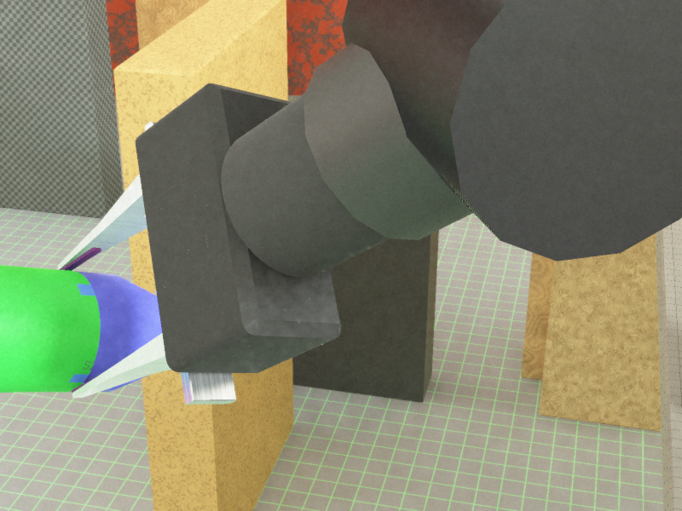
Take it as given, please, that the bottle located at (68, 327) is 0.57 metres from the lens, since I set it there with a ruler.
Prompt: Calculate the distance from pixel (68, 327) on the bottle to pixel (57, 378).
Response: About 0.029 metres

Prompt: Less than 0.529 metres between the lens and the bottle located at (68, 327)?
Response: No

